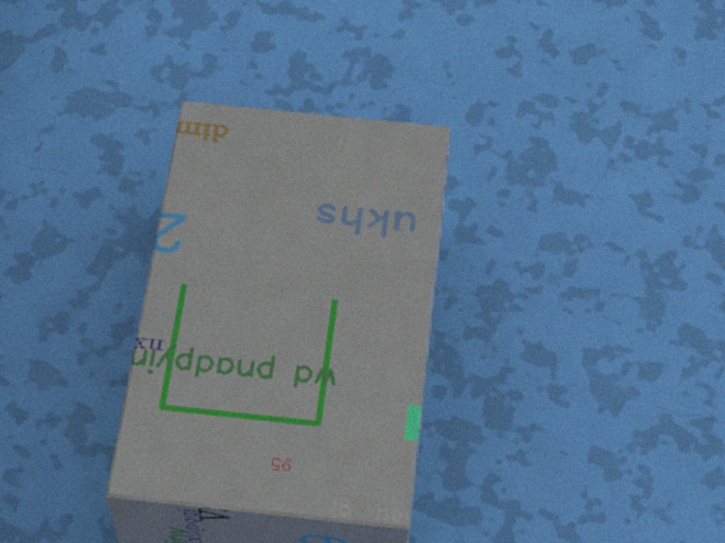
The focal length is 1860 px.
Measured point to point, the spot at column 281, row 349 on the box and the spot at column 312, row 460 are 3.4 cm apart.
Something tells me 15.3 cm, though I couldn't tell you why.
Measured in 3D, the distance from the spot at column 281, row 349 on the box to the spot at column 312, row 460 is 3.4 cm.
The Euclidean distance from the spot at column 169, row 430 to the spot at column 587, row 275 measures 16.4 cm.
